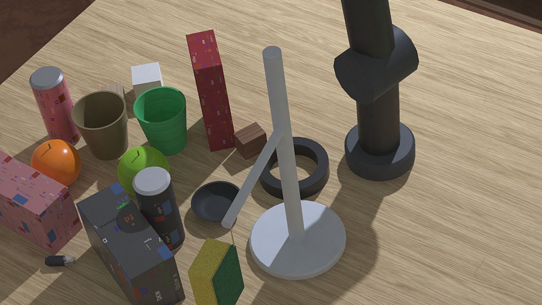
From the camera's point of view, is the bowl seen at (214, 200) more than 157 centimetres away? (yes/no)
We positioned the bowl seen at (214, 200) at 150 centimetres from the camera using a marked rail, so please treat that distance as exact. No
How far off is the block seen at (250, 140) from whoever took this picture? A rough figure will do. 153 centimetres
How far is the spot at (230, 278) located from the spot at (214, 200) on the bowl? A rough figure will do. 28 centimetres
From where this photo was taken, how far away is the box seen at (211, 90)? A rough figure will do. 148 centimetres
